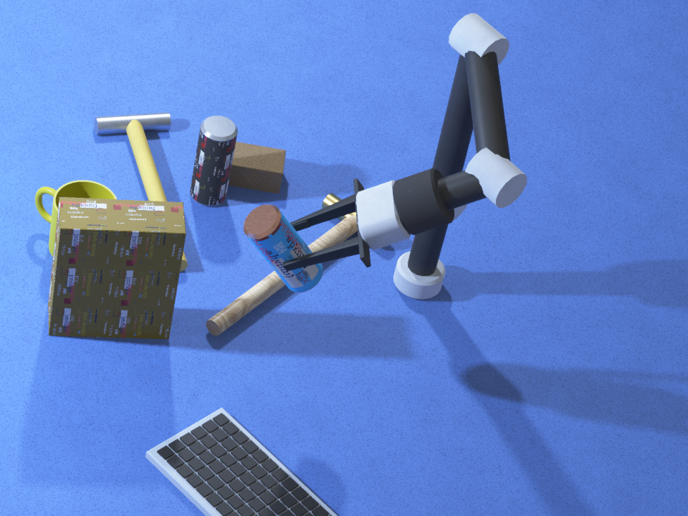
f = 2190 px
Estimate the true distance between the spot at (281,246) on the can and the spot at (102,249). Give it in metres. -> 0.24 meters
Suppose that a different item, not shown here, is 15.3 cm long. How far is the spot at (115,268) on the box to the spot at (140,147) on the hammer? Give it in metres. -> 0.38 meters
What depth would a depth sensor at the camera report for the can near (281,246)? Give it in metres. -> 2.77 meters
